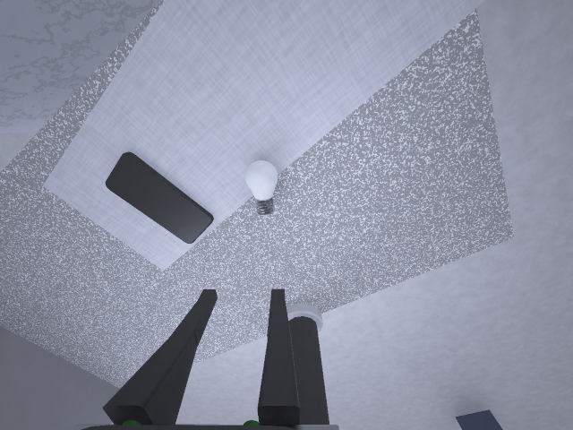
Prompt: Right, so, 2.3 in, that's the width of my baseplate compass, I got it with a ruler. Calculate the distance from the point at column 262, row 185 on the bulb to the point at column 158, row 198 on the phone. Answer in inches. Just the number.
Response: 6.8

